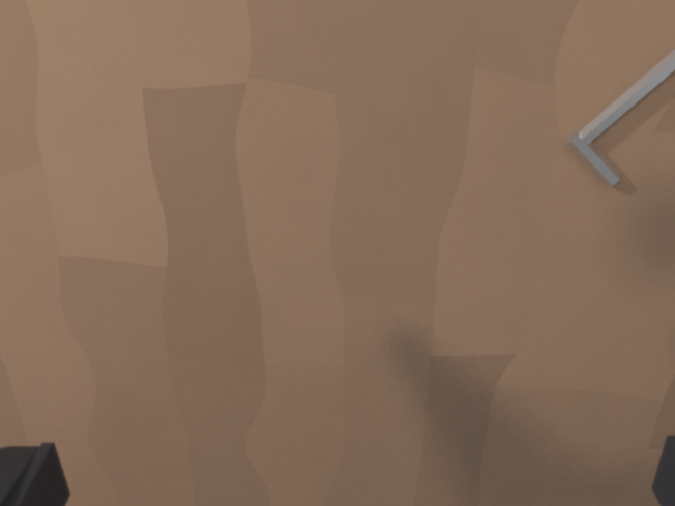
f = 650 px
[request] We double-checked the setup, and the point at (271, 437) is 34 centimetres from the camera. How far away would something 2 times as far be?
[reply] 68 centimetres
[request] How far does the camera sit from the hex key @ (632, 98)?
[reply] 24.8 centimetres
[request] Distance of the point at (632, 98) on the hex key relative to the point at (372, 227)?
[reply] 11.4 centimetres
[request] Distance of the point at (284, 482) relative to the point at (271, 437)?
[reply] 3.3 centimetres
